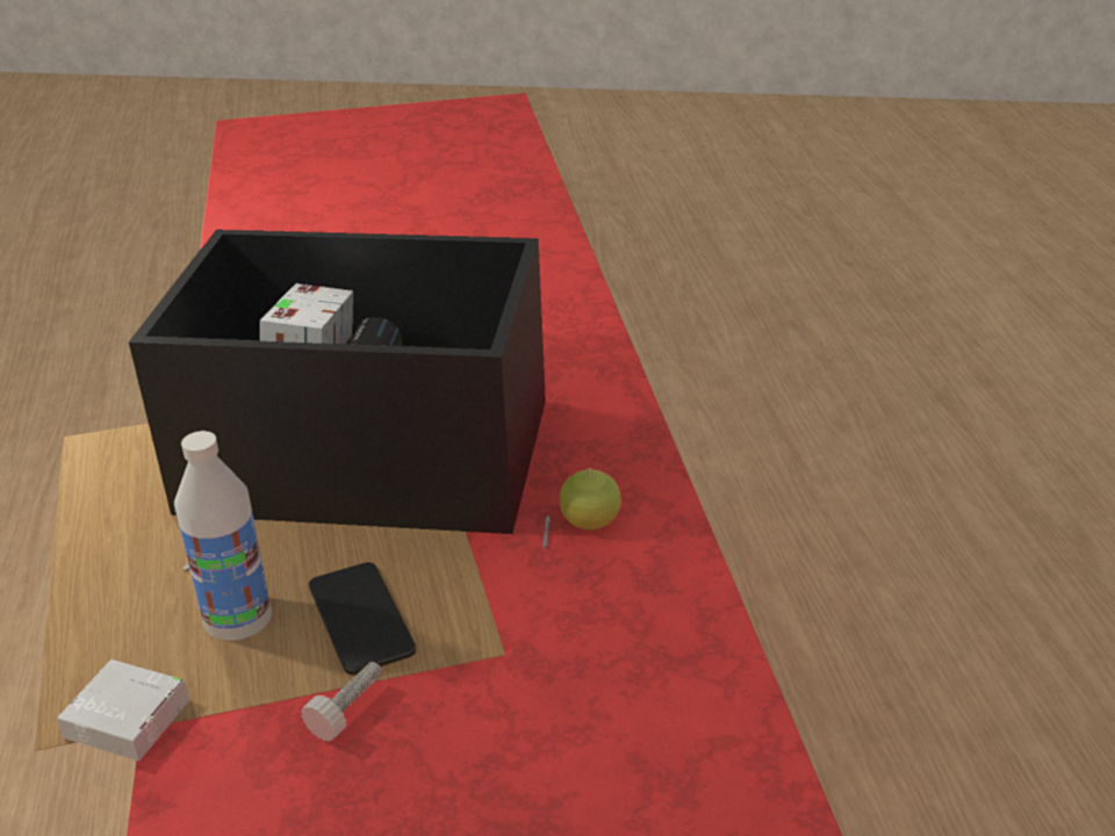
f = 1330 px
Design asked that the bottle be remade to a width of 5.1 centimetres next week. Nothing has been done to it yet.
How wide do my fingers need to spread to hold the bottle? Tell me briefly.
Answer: The bottle: about 6.6 centimetres.
